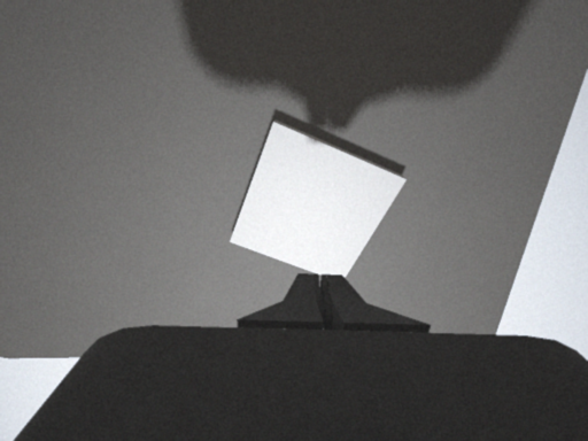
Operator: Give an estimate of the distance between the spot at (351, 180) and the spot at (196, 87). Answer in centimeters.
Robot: 11
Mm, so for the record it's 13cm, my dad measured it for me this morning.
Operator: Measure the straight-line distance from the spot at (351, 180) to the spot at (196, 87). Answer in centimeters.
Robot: 13
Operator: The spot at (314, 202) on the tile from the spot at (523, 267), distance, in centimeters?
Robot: 20
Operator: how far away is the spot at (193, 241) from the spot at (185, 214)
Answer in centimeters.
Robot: 3
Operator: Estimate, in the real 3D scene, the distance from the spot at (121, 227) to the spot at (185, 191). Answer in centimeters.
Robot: 7
